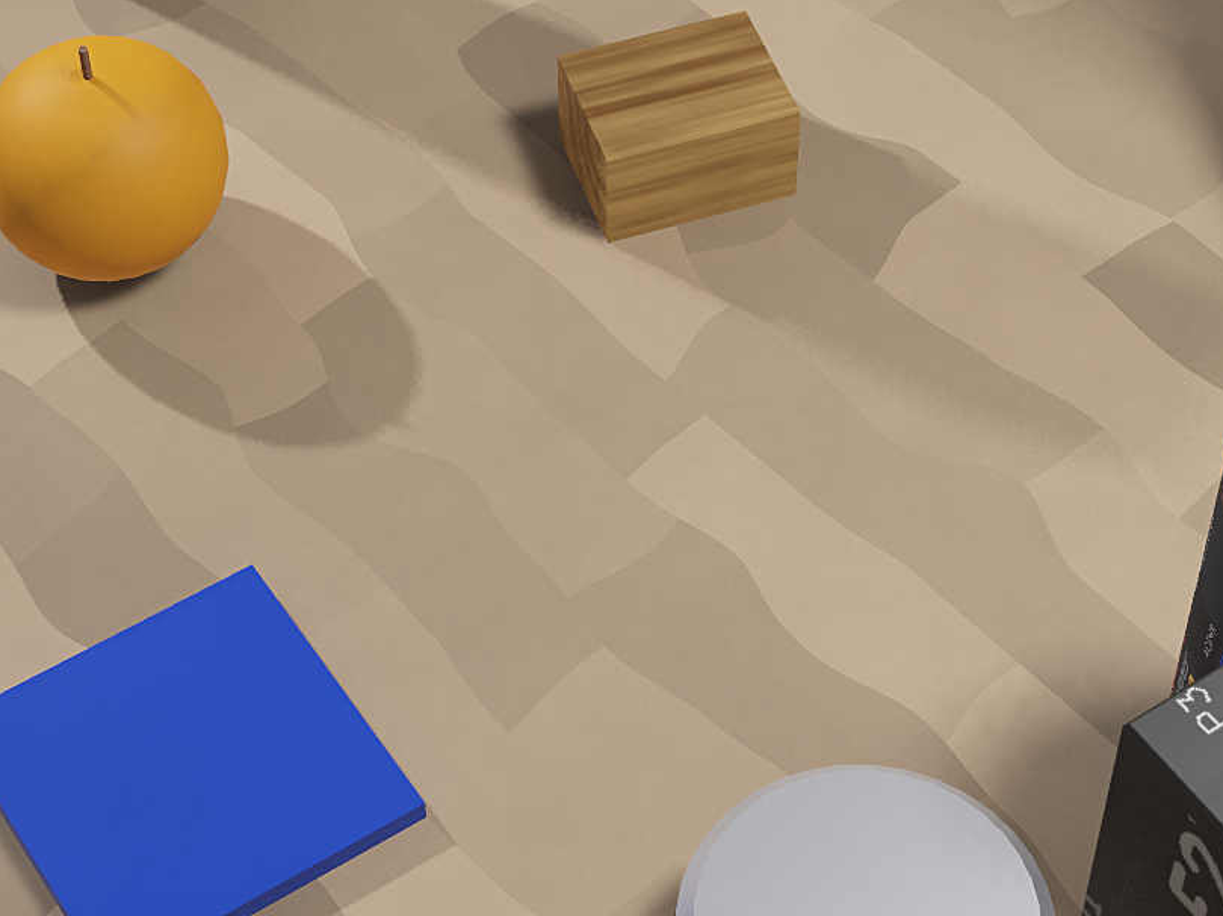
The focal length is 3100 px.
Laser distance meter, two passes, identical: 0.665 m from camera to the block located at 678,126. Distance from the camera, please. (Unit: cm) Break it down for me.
Depth: about 66.5 cm, as given
Answer: 66.5 cm
